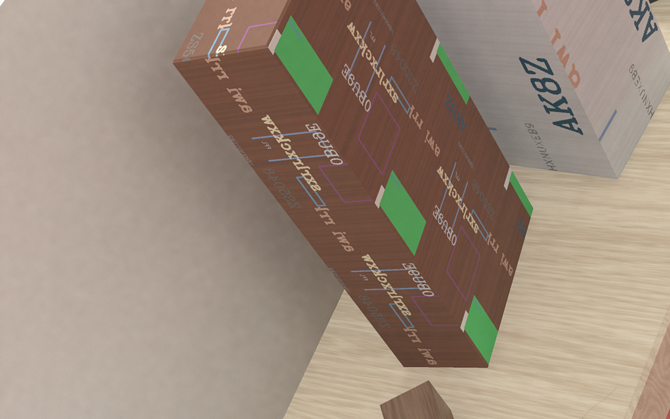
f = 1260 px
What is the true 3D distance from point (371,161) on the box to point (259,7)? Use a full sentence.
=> The distance from point (371,161) on the box to point (259,7) is 7 centimeters.
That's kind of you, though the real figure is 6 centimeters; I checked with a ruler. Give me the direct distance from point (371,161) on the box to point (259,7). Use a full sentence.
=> As the crow flies, point (371,161) on the box to point (259,7) is 6 centimeters.
